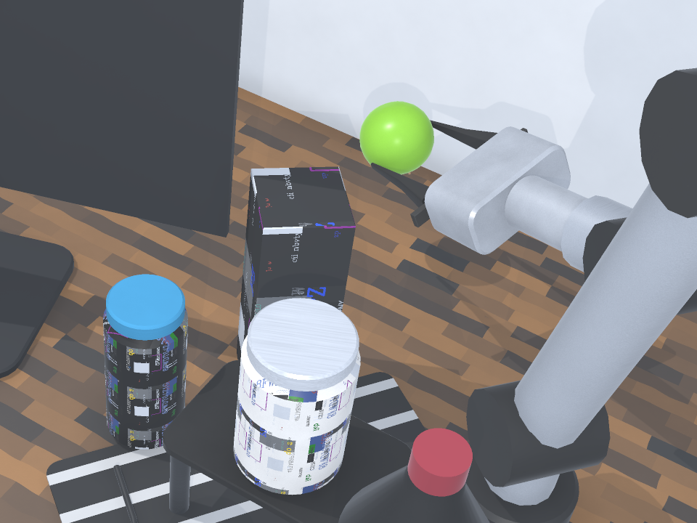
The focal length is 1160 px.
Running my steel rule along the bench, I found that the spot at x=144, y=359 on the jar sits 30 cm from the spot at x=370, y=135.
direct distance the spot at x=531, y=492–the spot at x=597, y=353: 19.1 cm
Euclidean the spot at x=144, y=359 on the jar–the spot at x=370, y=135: 30 cm
